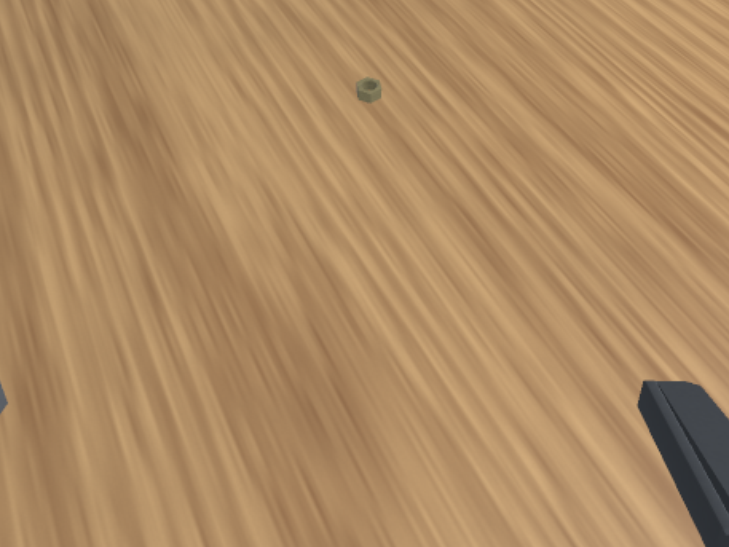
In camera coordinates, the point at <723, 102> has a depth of 267 millimeters.
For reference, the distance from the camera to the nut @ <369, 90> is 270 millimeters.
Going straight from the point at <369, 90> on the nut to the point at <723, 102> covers 155 millimeters.
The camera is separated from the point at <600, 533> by 171 millimeters.
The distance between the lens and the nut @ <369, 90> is 270 millimeters.
